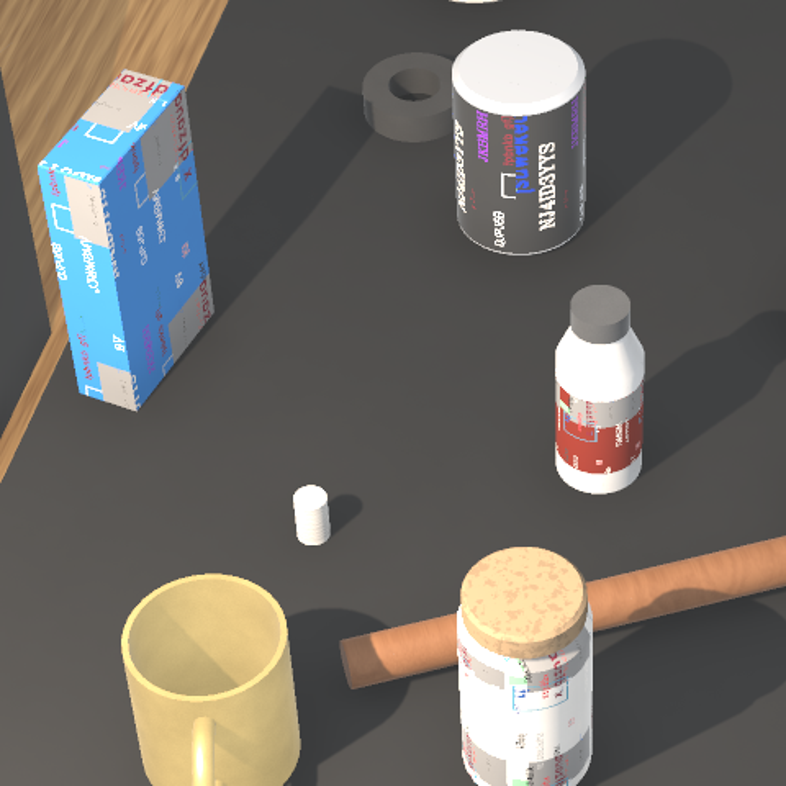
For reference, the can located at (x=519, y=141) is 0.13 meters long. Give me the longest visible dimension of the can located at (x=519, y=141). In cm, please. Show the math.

Real span ~ 13.0 cm (as stated)
So the length is 13.0 cm.
